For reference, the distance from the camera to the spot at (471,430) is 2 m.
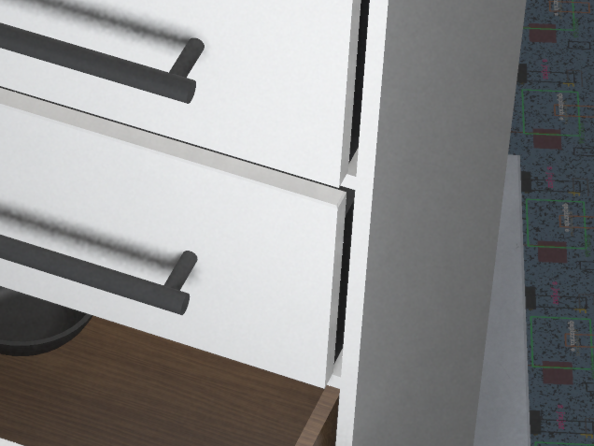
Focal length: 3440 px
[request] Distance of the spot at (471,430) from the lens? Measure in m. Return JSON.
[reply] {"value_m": 2}
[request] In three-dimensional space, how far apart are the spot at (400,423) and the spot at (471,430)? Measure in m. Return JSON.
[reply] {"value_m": 0.22}
